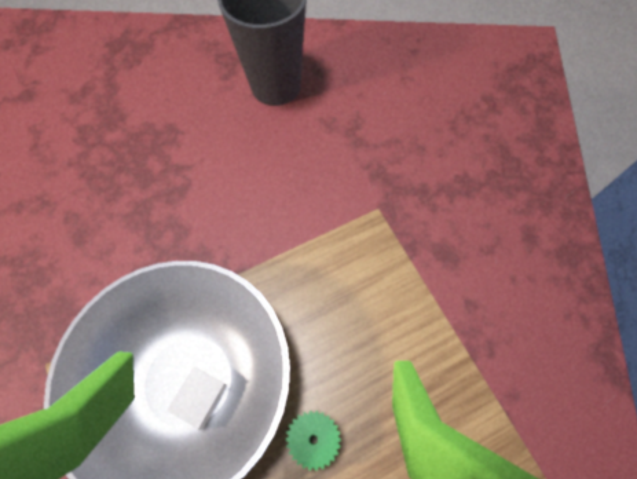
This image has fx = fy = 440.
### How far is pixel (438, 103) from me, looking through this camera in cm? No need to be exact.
46 centimeters

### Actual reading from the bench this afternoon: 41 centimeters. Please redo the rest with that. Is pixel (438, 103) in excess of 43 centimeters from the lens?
Nope

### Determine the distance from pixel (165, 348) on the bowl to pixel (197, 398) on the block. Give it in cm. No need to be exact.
5 centimeters

